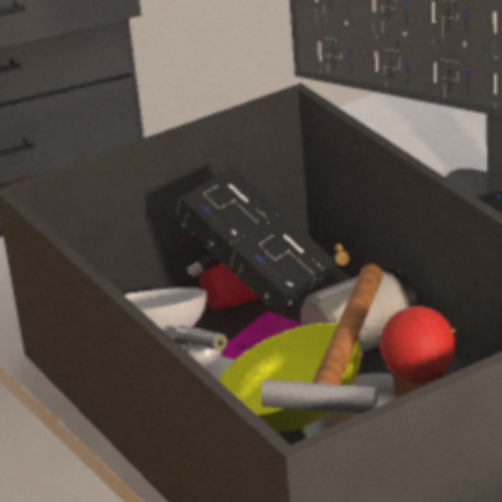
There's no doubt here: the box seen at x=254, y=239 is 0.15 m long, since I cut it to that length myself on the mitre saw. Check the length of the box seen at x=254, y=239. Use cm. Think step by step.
Real size ~ 15.0 cm (given)
Answer: 15.0 cm
